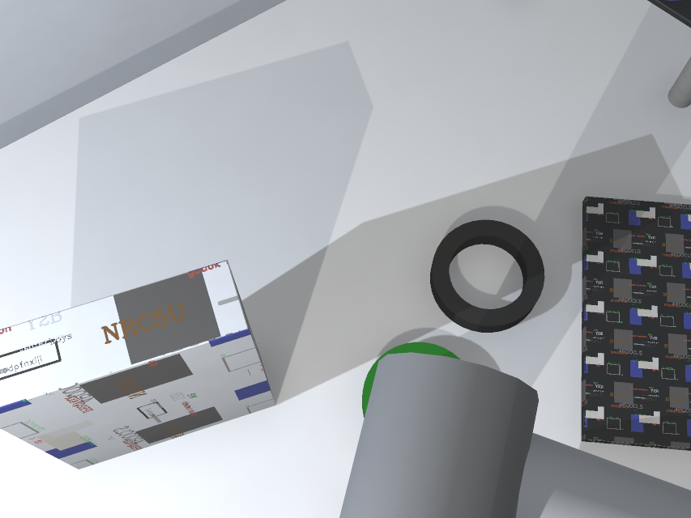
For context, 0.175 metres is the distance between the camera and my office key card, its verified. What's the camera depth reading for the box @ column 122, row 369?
The camera is 0.667 metres from the box @ column 122, row 369.
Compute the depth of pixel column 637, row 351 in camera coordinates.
Estimated at 0.93 metres.
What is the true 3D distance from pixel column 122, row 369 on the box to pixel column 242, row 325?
approx 0.087 metres
